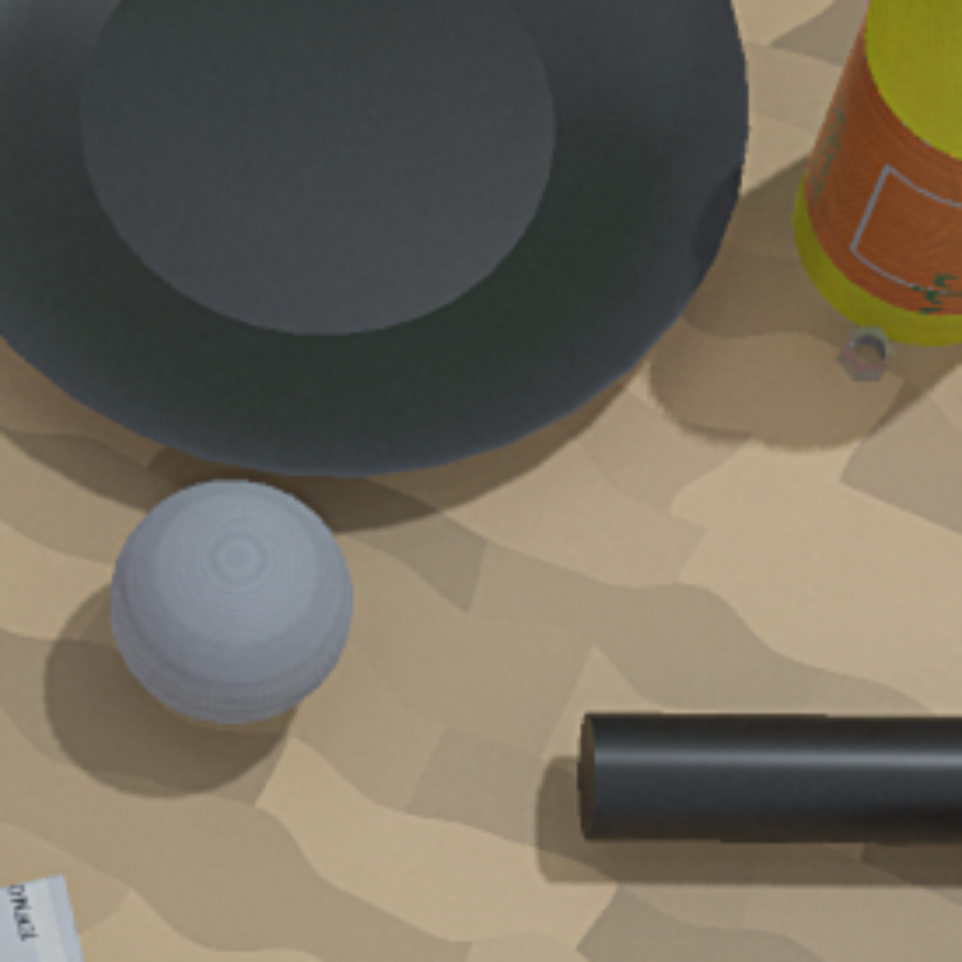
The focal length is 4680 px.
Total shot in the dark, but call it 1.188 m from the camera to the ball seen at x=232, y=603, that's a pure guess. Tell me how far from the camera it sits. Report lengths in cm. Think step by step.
Physical span ≈ 4.6 cm
Endpoints: (146, 517), (317, 688)
Span in the image = √((317 − 146)² + (688 − 517)²) = 242 px
Distance = focal length × physical span / span in the image = 4680 × 4.6 / 242 = 89.0 cm
